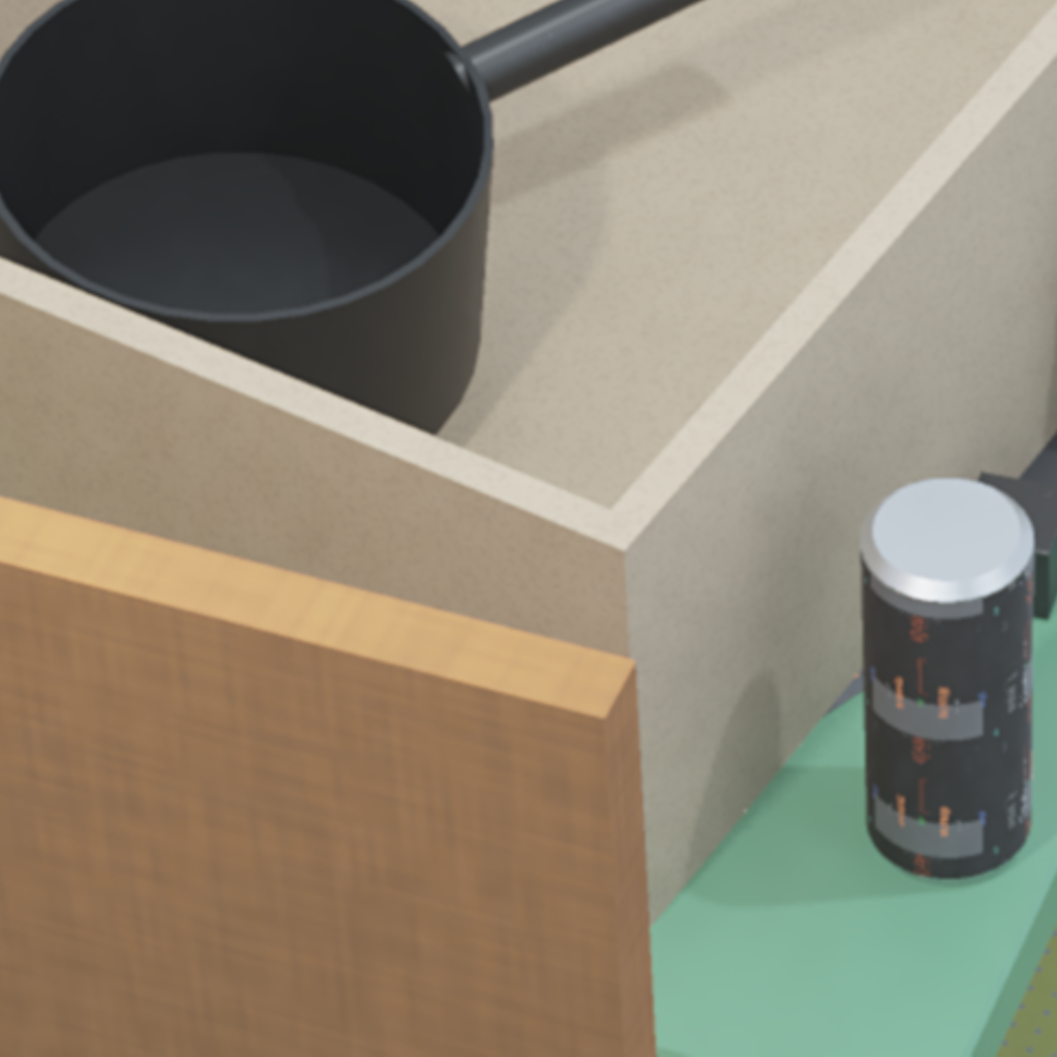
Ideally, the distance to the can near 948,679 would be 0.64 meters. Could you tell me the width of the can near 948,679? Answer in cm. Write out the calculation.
Distance from the camera: about 201.4 cm
Edges: (863, 680), (1031, 680)
Size in the image = 1031 - 863 = 168 px
Focal length: about 6510 px
Real size = distance from the camera * size in the image / focal length = 201.4 * 168 / 6510 = 5.2 cm
